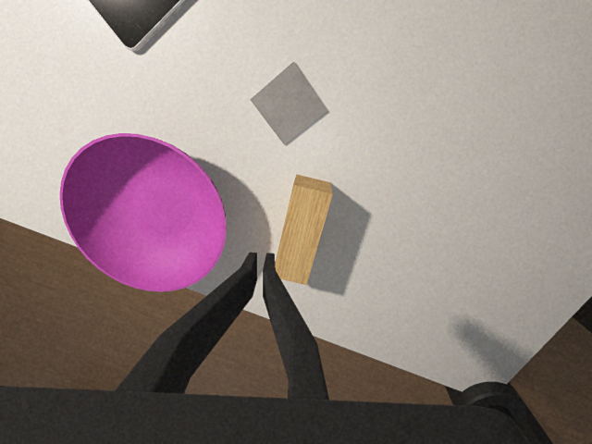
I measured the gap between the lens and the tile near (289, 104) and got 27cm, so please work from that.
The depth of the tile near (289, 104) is 27cm.
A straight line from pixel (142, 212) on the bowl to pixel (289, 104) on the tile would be 18.9cm long.
